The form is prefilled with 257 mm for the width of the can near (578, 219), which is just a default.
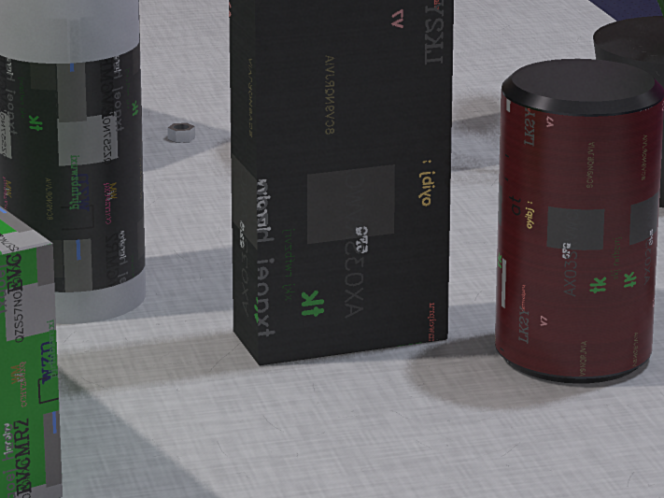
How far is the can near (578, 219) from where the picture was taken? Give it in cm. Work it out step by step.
True size ≈ 6.5 cm
Opposite edges: (497, 219), (658, 223)
Size in the image = √((658 - 497)² + (223 - 219)²) = 161 px
Focal length ≈ 2370 px
Depth = focal length · true size / size in the image = 2370 · 6.5 / 161 = 95.7 cm
